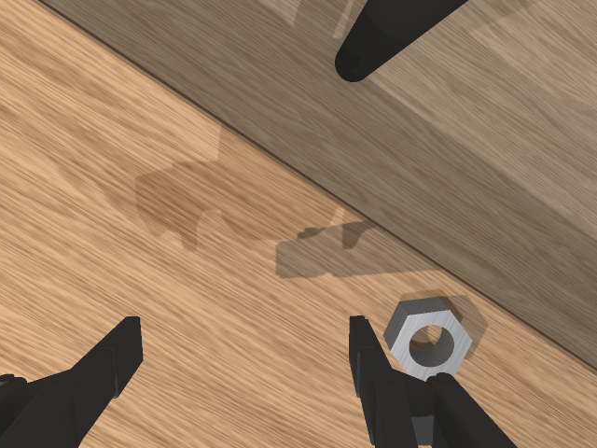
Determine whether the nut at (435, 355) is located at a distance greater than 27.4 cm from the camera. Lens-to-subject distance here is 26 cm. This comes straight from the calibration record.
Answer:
No.
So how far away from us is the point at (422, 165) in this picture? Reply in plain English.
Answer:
114.3 cm from the camera.
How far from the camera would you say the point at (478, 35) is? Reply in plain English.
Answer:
108.6 cm from the camera.
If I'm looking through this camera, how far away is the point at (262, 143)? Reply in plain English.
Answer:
The depth is 112.5 cm.
